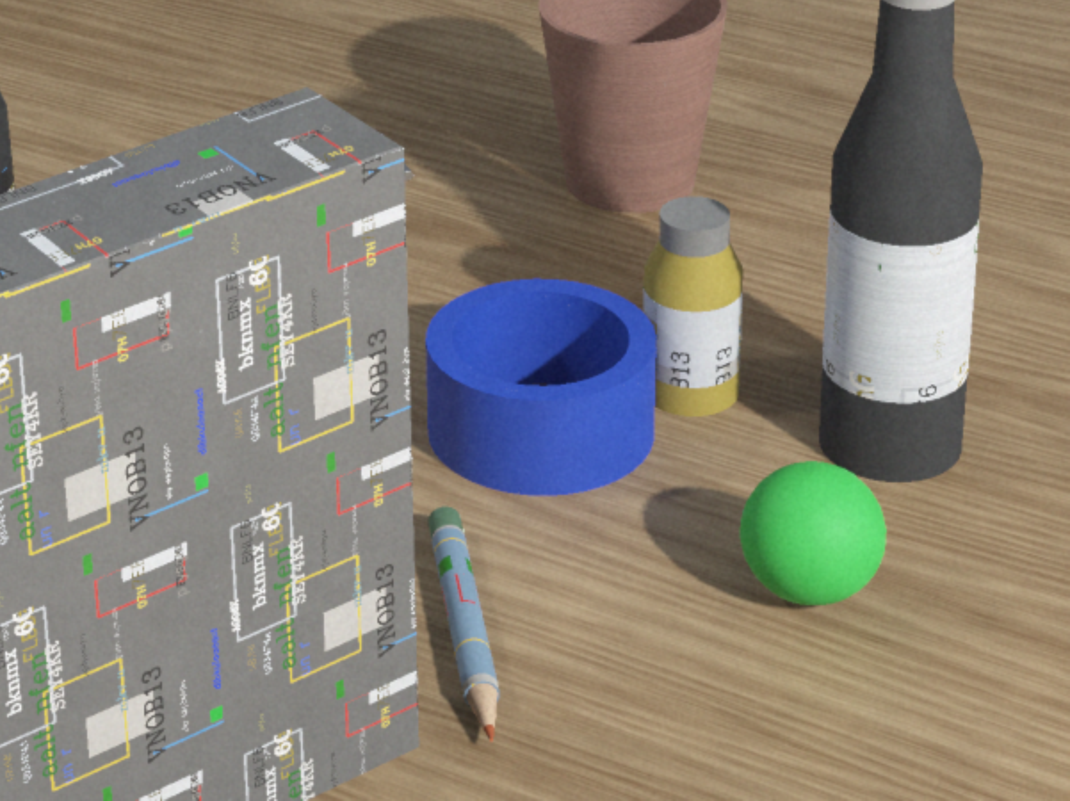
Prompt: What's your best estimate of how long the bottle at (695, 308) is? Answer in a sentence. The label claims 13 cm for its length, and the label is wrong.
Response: The longest visible dimension of the bottle at (695, 308) is 9.7 cm.

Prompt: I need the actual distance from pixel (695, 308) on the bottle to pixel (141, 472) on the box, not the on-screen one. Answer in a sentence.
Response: As the crow flies, pixel (695, 308) on the bottle to pixel (141, 472) on the box is 37.6 cm.

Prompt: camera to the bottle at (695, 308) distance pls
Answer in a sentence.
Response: The bottle at (695, 308) has a depth from the camera of 132.7 cm.

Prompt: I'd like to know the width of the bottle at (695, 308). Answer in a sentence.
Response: The physical width of the bottle at (695, 308) comes out to 4.2 cm.

